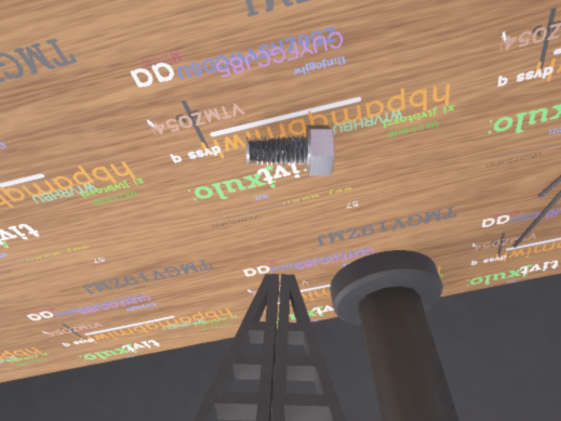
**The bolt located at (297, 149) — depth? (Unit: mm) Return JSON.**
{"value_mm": 241}

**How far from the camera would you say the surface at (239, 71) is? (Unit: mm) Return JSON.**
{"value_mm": 222}

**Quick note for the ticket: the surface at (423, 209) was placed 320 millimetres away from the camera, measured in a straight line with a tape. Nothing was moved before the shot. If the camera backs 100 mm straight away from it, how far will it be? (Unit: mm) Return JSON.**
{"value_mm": 420}

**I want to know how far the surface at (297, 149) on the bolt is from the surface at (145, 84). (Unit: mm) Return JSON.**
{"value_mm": 83}

